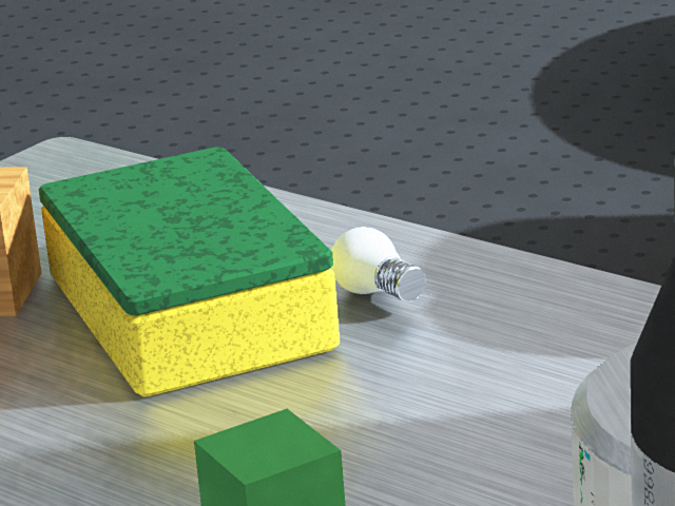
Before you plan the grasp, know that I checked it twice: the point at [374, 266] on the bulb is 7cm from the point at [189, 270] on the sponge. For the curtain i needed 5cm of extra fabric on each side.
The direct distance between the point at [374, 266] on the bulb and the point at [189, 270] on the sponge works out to 7cm.
